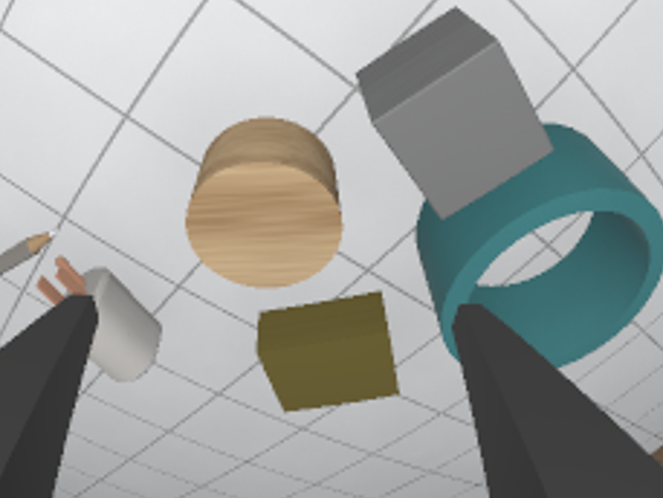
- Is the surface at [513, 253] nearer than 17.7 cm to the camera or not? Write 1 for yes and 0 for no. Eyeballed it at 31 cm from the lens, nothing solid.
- 0
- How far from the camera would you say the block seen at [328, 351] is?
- 22.1 cm.
